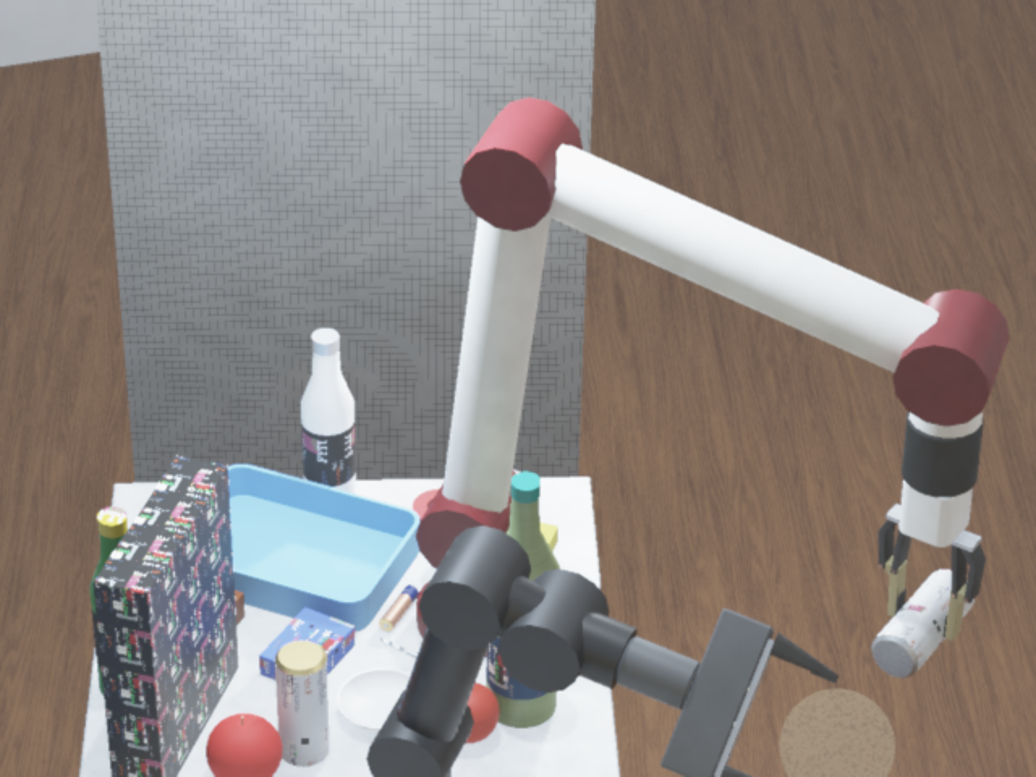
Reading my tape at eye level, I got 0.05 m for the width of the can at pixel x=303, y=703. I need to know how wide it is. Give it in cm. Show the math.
Physical size = 5.0 cm (given)
So the width is 5.0 cm.
